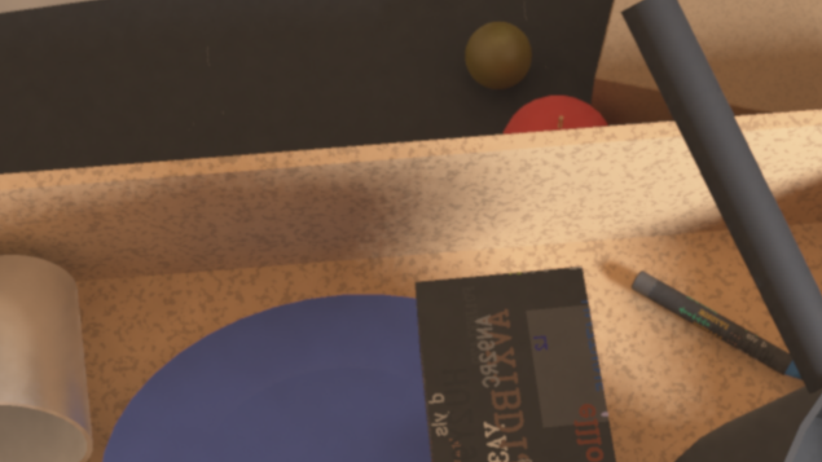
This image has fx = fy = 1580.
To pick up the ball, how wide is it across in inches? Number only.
1.5

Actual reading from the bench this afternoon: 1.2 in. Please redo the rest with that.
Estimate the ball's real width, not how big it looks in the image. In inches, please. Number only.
1.2

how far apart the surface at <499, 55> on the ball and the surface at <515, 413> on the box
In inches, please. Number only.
9

